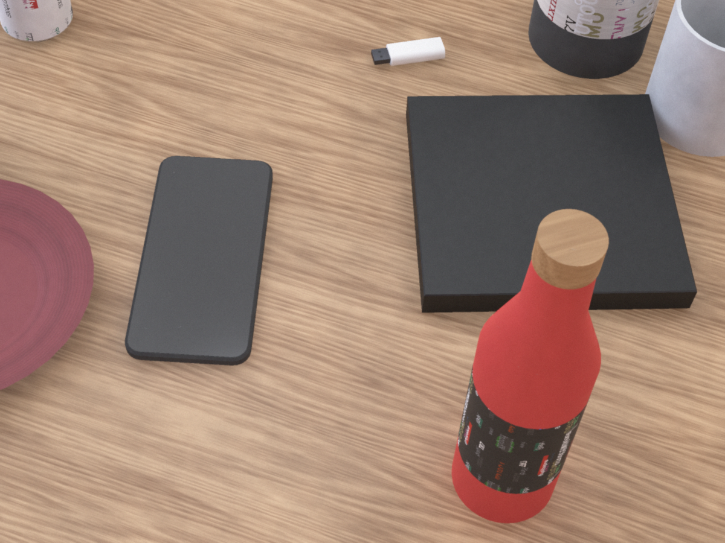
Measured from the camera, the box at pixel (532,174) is 78.8 cm away.
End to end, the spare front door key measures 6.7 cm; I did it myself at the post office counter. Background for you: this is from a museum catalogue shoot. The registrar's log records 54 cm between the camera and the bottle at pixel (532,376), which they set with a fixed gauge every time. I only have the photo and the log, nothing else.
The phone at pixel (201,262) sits 74.8 cm from the camera.
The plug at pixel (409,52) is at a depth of 85.9 cm.
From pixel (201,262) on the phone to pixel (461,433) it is 21.5 cm.
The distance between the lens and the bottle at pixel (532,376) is 54 cm.
